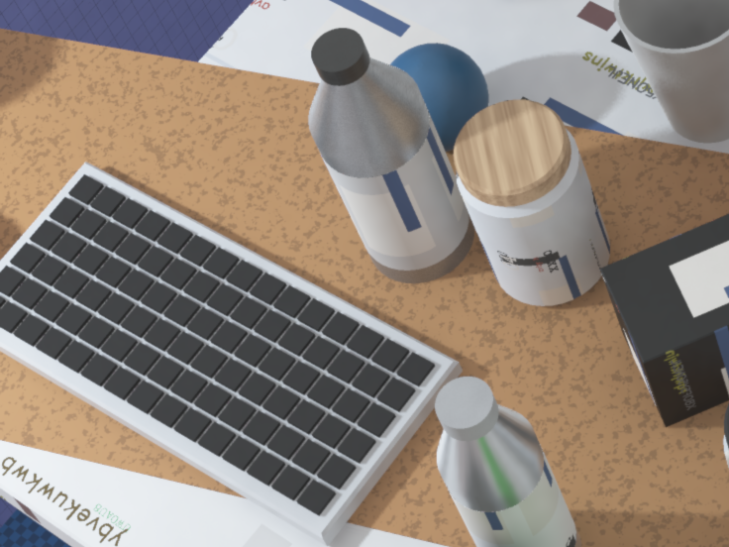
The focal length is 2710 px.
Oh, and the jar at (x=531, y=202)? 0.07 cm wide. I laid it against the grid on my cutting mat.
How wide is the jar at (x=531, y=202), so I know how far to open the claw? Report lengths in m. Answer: I think there's been a mix-up: it looks like 0.07 m, not 0.07 cm.
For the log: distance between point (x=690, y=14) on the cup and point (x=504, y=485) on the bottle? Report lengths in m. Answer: roughly 0.36 m
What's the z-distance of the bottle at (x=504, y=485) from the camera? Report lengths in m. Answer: roughly 1.38 m
